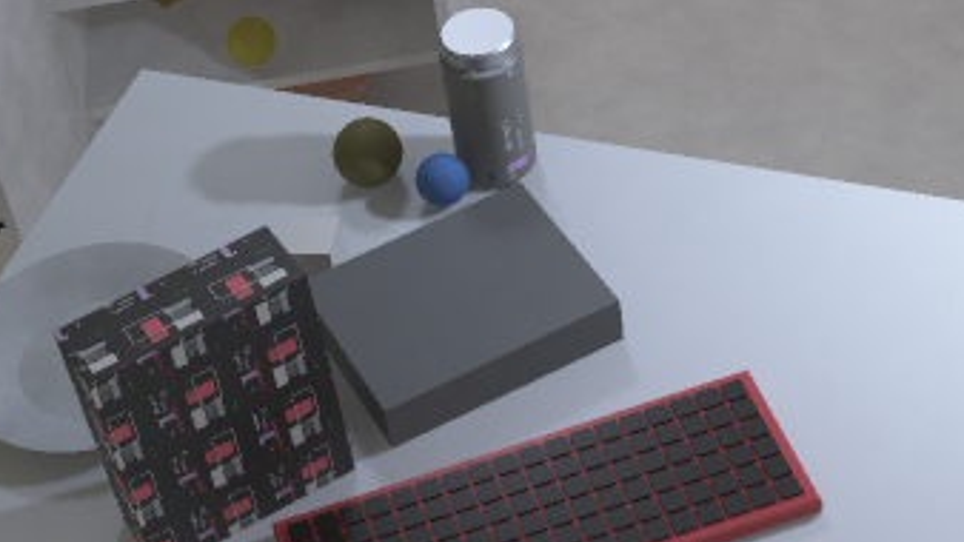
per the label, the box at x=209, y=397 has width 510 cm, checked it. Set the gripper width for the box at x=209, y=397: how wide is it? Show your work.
510 cm can't be right, so I'll go by the picture.
Depth ≈ 147.7 cm
Edges: (102, 455), (324, 344)
Apparent span = √((324 - 102)² + (455 - 344)²) = 248 px
Focal length ≈ 2220 px
True span = depth × apparent span / focal length = 147.7 × 248 / 2220 = 16.5 cm
